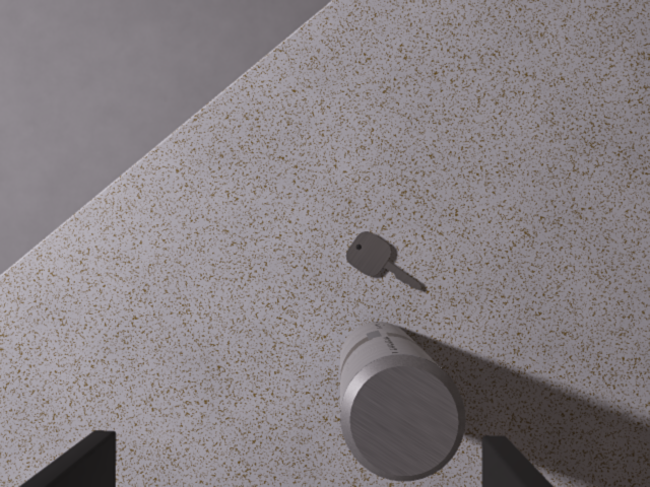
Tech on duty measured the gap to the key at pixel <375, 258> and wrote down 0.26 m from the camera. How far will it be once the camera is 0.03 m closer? That comes to 0.23 m.
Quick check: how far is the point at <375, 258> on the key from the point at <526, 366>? 0.1 m
